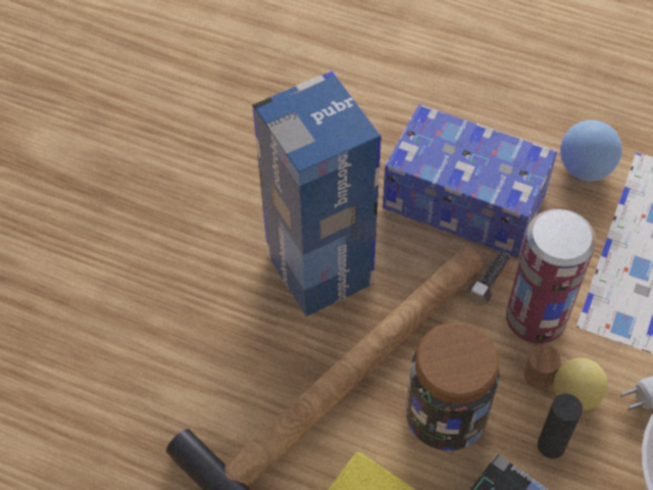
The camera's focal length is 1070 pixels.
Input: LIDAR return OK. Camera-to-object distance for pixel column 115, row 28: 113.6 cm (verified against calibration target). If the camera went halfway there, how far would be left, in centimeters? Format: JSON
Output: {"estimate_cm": 56.8}
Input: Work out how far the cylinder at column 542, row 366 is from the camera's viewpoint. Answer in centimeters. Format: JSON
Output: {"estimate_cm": 87.8}
